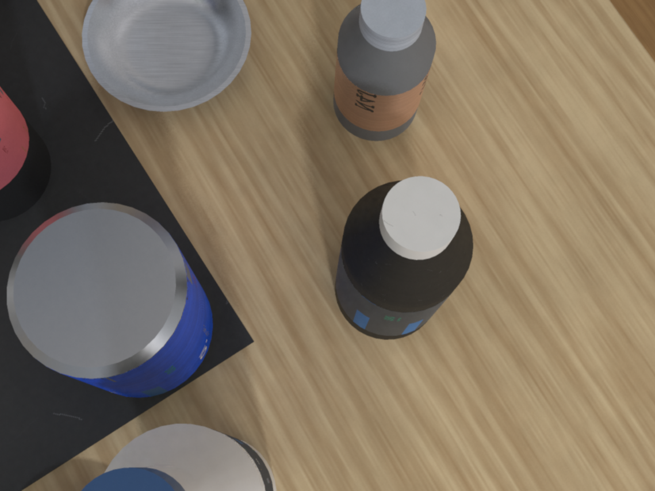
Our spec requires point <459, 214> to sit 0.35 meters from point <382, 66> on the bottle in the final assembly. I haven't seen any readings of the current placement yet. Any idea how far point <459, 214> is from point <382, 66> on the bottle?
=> Around 0.112 meters.
